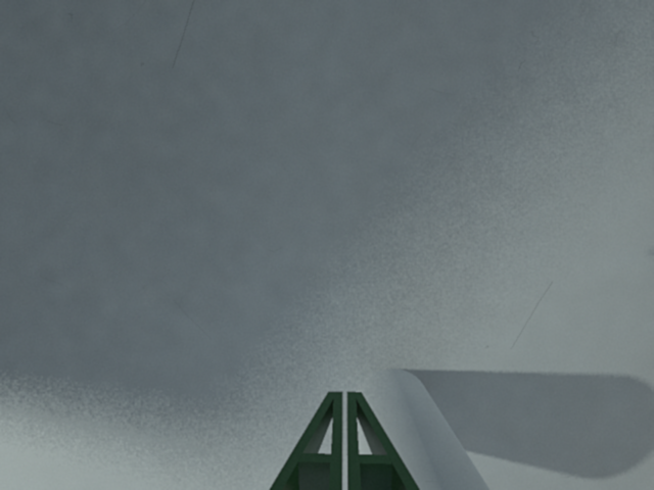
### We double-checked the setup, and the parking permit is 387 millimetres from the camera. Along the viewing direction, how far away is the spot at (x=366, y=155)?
238 millimetres

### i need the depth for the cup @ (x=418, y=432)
203 millimetres

